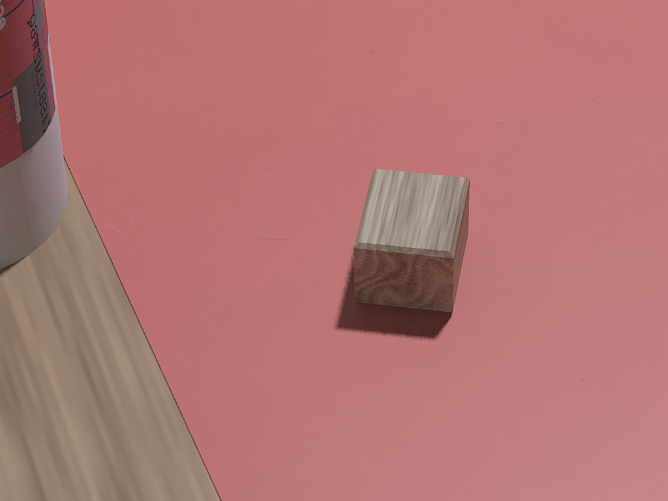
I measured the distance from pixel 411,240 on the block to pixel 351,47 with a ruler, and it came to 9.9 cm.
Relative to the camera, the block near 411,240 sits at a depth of 55.2 cm.
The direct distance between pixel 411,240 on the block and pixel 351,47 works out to 9.9 cm.
